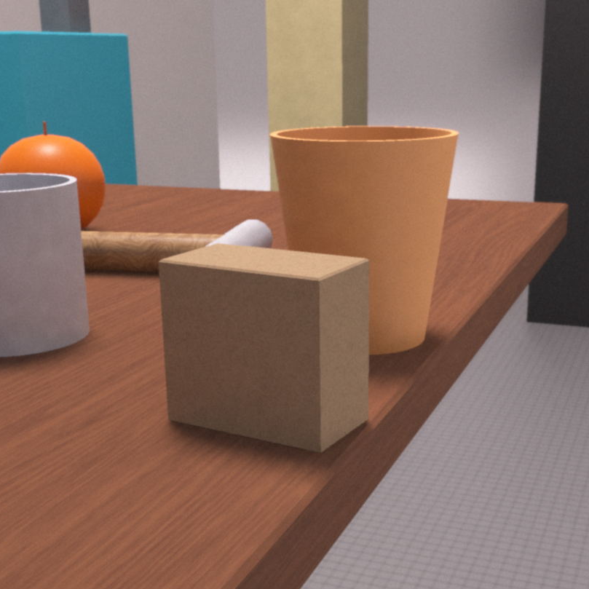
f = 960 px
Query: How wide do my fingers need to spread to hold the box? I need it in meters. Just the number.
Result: 0.076
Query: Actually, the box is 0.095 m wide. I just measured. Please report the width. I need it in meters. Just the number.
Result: 0.095
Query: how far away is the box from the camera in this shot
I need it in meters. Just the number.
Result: 0.419
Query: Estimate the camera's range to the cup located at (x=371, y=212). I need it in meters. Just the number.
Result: 0.522
